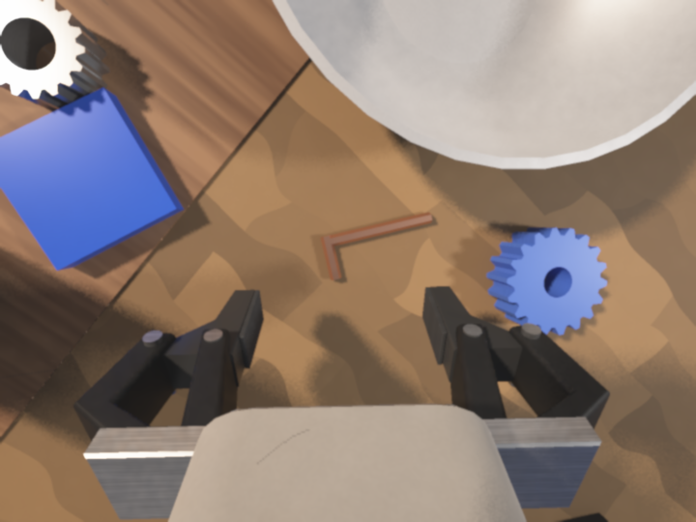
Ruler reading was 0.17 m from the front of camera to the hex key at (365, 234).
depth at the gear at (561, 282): 0.178 m
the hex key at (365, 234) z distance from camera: 0.17 m
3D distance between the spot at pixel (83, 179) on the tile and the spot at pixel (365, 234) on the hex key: 0.116 m
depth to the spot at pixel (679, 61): 0.136 m
